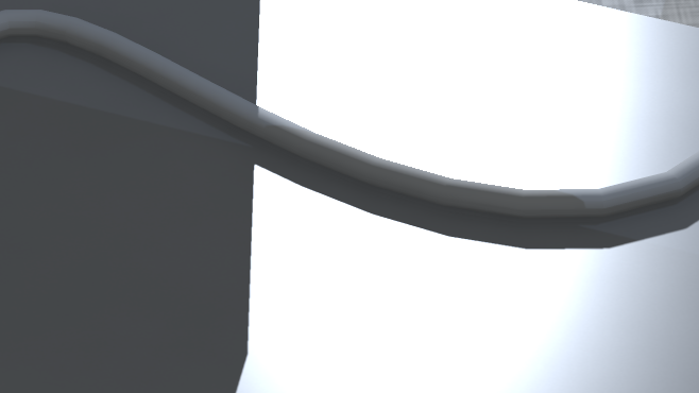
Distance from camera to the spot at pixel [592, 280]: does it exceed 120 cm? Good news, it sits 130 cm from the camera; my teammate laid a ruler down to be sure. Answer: Yes
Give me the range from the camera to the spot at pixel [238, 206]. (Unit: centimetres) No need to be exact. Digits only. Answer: 133
